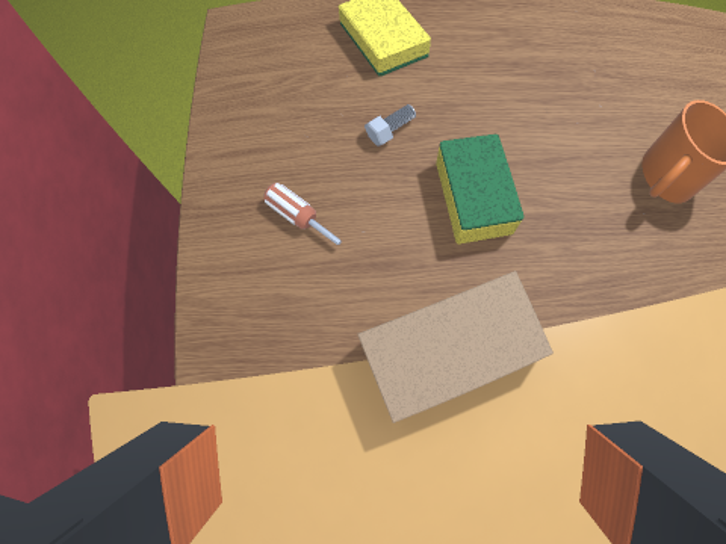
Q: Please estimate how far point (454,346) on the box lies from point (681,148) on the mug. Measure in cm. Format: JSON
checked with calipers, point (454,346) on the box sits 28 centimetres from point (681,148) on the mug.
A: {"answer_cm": 28}
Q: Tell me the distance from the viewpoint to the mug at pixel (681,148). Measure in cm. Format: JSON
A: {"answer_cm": 37.7}
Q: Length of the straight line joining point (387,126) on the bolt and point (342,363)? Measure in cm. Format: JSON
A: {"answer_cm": 22.1}
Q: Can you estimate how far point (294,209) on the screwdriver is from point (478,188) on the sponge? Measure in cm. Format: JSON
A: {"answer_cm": 16.2}
